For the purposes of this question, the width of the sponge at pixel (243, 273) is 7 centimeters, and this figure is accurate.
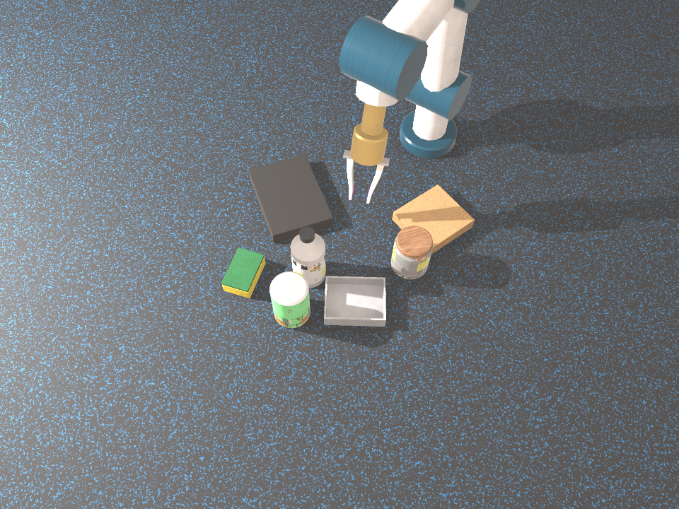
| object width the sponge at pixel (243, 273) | 7 centimeters |
